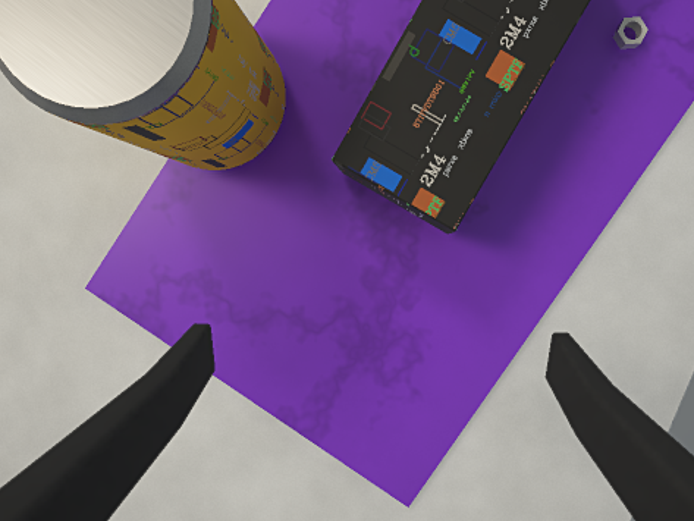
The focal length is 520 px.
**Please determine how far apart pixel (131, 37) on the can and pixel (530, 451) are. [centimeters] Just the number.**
25.5

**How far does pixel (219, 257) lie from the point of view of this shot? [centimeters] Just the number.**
28.2

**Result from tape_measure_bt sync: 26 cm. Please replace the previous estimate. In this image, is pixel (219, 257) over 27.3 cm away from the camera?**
no

